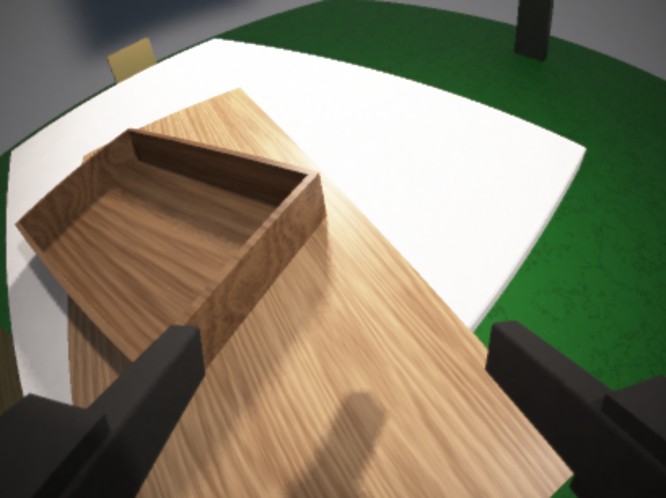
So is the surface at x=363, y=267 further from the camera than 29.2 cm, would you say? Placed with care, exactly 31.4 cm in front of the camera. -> yep
